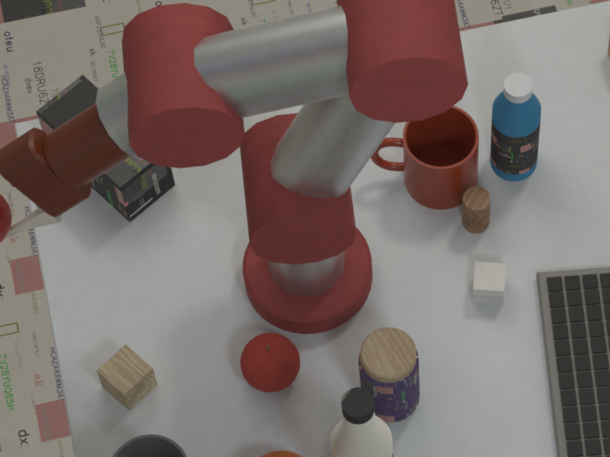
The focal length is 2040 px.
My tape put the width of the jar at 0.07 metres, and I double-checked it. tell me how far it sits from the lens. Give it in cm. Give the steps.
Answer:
Actual size = 7.0 cm (from the question)
Edge pixels: (359, 375), (419, 374)
Size in pixels = sqrt((419 - 359)^2 + (375 - 374)^2) = 60 px
Depth = focal length * actual size / size in pixels = 2040 * 7.0 / 60 = 238.0 cm
